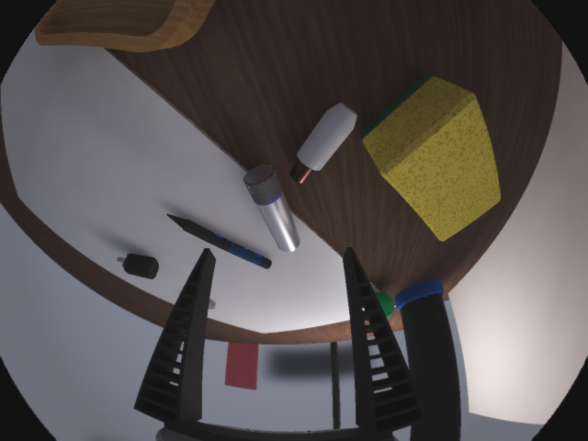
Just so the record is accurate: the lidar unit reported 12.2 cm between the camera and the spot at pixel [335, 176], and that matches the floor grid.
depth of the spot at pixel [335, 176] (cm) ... 12.2
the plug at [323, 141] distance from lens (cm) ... 8.9
